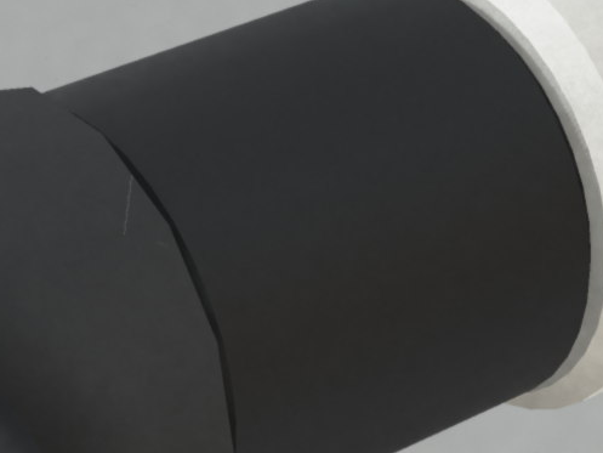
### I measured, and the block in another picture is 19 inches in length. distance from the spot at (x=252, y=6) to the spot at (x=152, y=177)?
74.1 inches

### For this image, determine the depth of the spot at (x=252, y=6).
90 inches

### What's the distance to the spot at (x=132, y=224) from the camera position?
15.8 inches

